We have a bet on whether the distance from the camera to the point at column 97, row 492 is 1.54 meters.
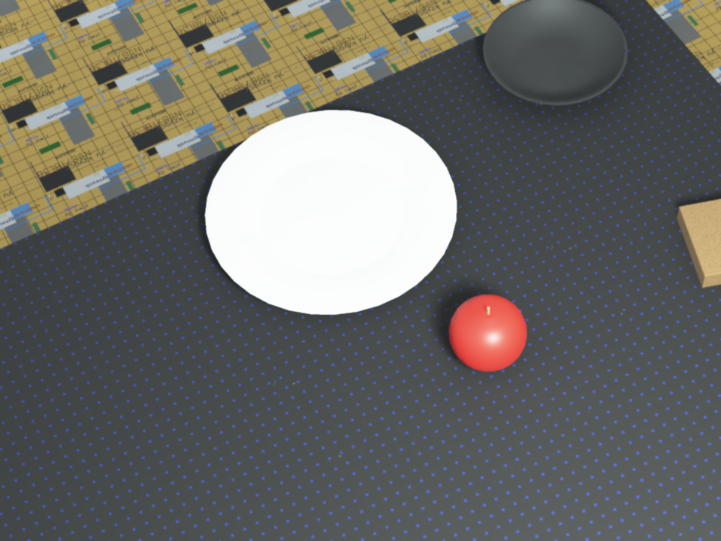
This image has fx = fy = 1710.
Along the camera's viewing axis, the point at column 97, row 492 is 1.58 meters out.
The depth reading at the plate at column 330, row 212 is 1.74 meters.
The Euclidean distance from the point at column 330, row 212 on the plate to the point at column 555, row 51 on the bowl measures 0.32 meters.
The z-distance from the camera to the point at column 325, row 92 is 2.88 meters.
